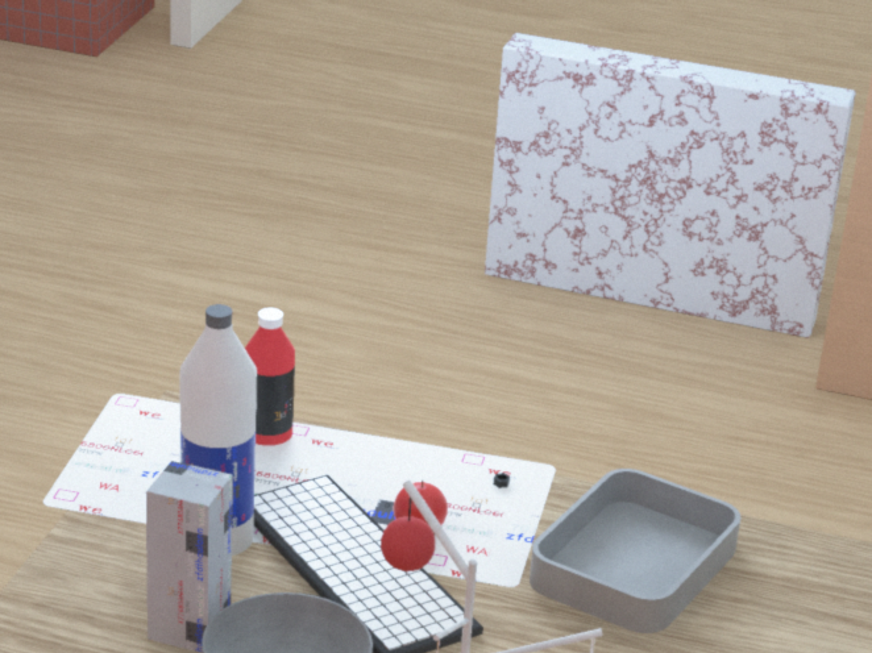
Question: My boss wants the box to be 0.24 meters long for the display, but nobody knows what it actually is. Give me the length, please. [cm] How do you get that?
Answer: Depth ≈ 252.3 cm
Edges: (187, 648), (190, 465)
Size in the image = sqrt((190 - 187)^2 + (648 - 465)^2) = 183 px
Focal length ≈ 2280 px
True size = depth * size in the image / focal length = 252.3 * 183 / 2280 = 20.3 cm
